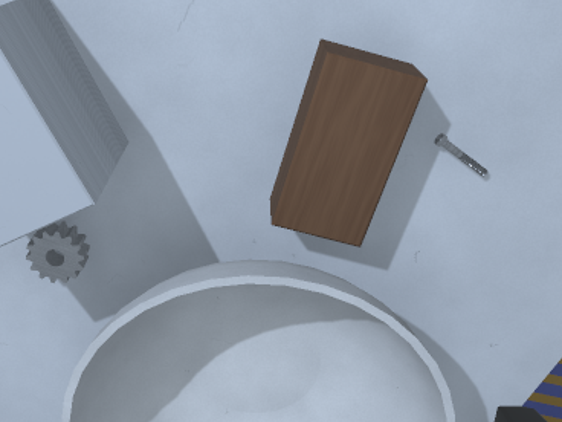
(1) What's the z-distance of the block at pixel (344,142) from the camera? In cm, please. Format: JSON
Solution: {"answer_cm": 22}
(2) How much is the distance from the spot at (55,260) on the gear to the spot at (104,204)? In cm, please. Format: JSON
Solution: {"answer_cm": 3}
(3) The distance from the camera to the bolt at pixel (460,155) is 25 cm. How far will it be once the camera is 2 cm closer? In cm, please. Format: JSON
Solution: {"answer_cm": 23}
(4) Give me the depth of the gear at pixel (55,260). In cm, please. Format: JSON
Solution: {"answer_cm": 26}
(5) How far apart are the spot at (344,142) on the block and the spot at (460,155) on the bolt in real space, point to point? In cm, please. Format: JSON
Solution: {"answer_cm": 5}
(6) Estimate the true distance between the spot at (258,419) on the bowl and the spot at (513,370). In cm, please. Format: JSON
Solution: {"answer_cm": 12}
